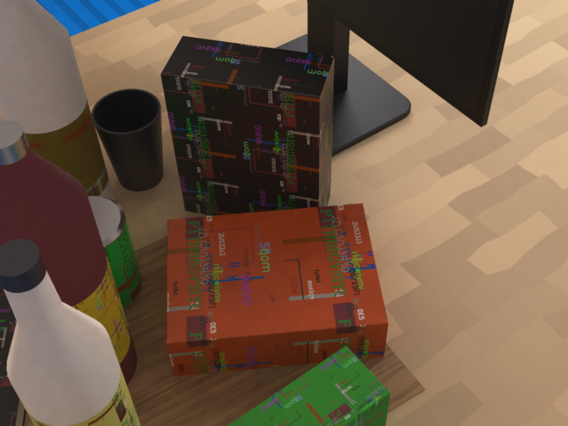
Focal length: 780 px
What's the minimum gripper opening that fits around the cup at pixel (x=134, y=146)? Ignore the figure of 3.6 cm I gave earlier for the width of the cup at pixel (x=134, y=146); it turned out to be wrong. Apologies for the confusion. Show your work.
Distance ≈ 88.9 cm
Opposite edges: (101, 141), (162, 139)
Size in pixels = √((162 − 101)² + (141 − 139)²) = 61 px
True size = distance × size in pixels ÷ focal length = 88.9 × 61 ÷ 780 = 7.0 cm
